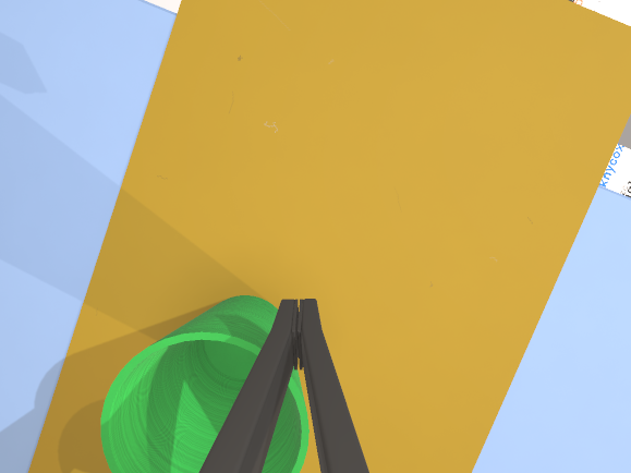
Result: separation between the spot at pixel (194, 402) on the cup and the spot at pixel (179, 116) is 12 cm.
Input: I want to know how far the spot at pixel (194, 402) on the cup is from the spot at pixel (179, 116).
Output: 12 cm
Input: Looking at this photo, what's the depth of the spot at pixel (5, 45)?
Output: 16.3 cm
